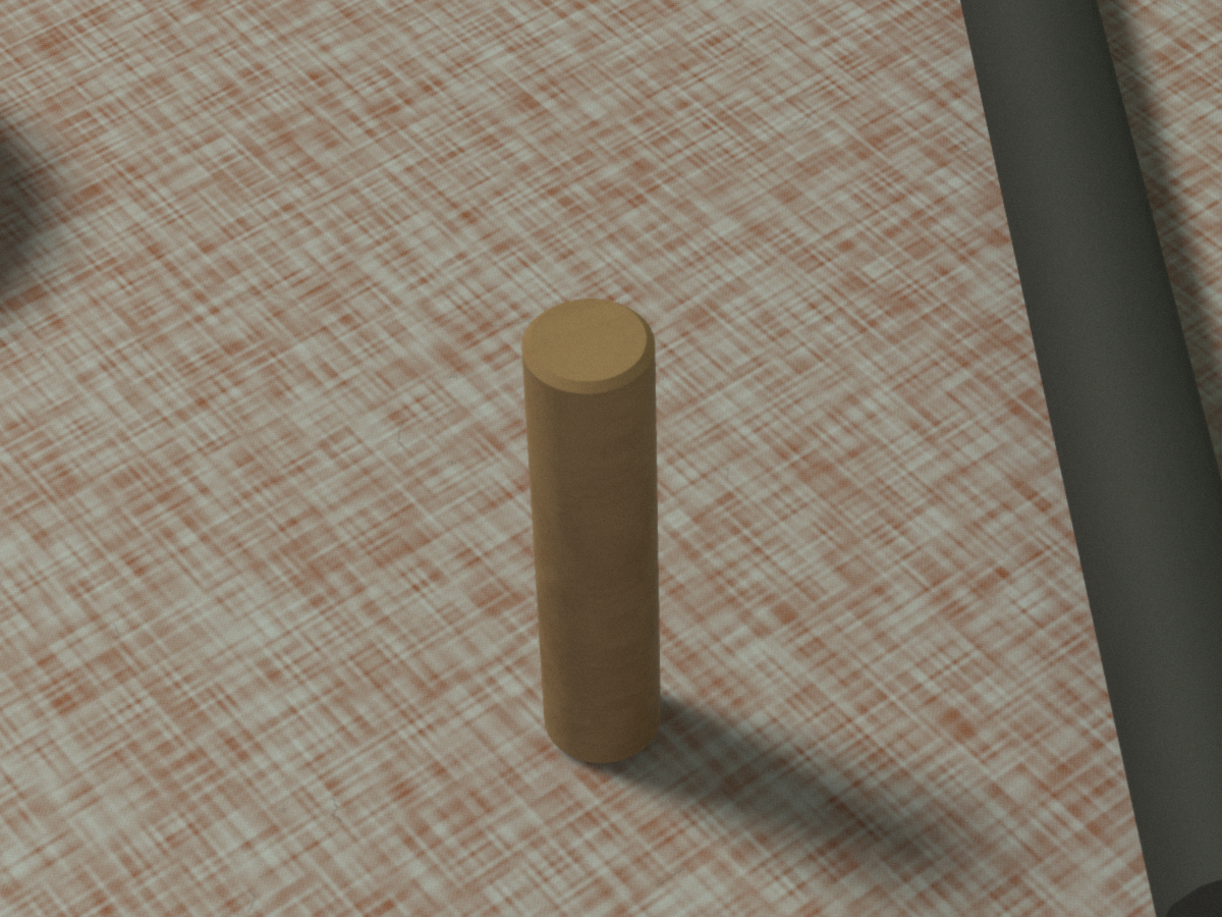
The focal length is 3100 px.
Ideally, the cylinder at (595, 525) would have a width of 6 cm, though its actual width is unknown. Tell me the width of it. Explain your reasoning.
Distance ≈ 44.5 cm
Edge pixels: (532, 531), (656, 529)
Apparent size = √((656 − 532)² + (531 − 529)²) = 124 px
Actual size = distance × apparent size / focal length = 44.5 × 124 / 3100 = 1.8 cm
